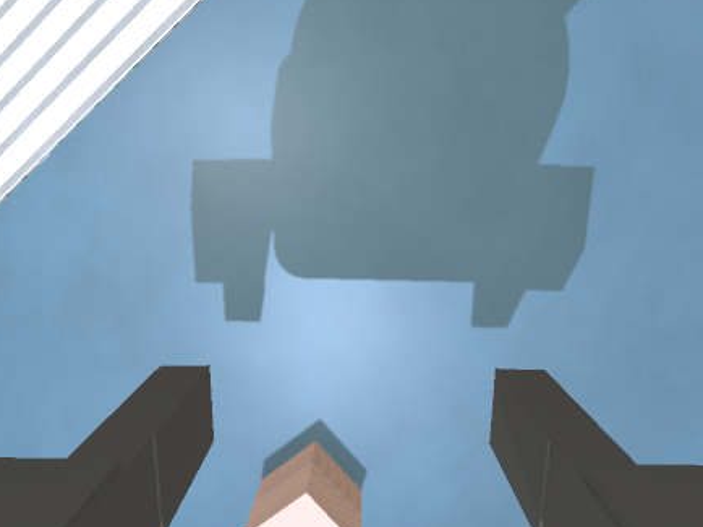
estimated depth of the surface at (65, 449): 0.167 metres
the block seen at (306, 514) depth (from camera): 0.138 metres
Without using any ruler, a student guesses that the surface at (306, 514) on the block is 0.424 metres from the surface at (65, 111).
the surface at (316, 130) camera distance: 0.14 metres
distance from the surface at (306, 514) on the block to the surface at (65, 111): 0.148 metres
